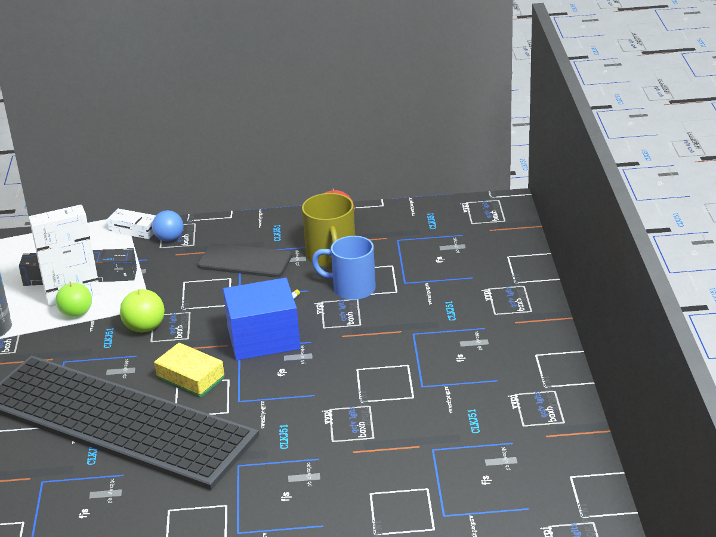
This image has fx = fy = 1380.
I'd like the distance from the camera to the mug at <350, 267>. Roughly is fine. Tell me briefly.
Maybe 230 cm.
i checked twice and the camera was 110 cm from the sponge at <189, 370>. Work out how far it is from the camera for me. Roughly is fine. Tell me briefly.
The depth is 110 cm.
